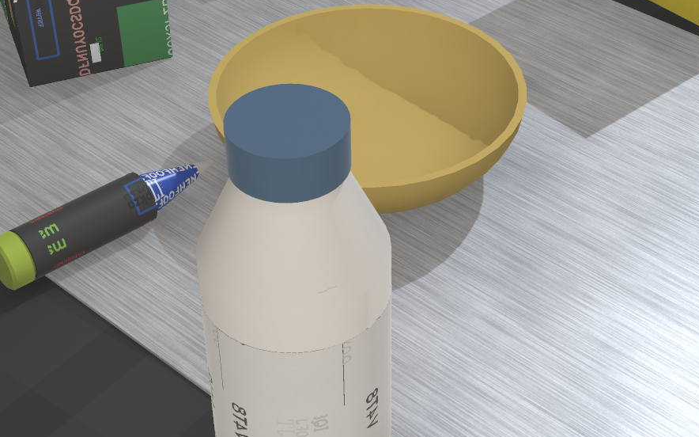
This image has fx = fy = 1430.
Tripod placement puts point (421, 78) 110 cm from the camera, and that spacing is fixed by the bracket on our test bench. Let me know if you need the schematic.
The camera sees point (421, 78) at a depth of 110 cm.
